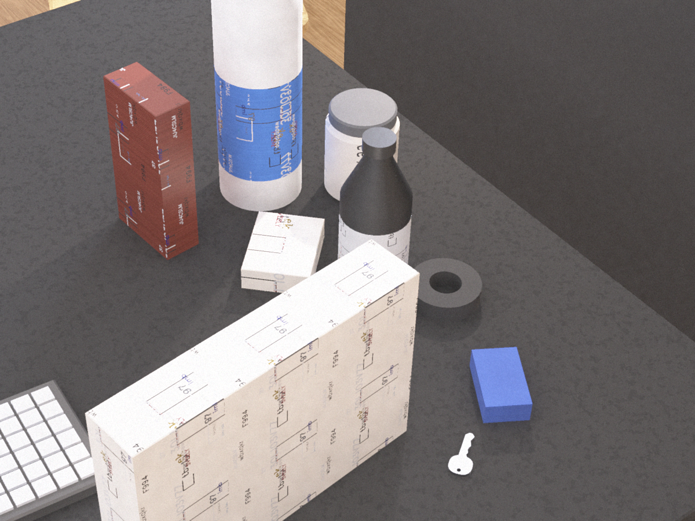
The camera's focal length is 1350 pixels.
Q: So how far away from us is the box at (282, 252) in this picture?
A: 1.335 m.
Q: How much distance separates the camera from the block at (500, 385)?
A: 1.216 m.
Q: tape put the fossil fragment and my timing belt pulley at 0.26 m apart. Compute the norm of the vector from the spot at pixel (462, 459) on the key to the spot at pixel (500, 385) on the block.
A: 0.083 m.
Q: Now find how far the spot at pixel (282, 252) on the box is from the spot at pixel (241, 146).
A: 0.12 m.
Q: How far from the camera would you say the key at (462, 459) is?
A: 1.174 m.
